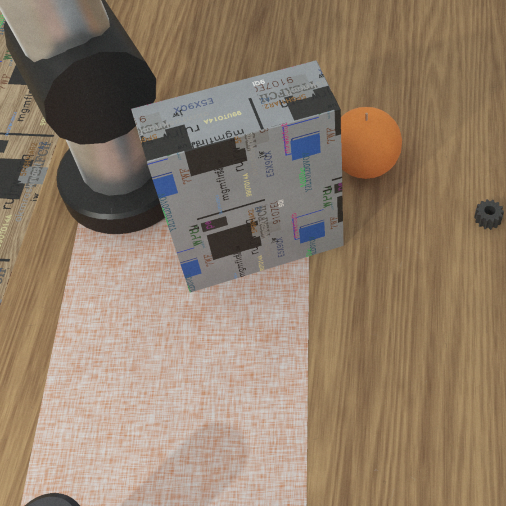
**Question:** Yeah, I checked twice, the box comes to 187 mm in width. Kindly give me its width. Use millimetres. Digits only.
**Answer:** 187

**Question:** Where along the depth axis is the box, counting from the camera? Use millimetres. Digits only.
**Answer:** 802

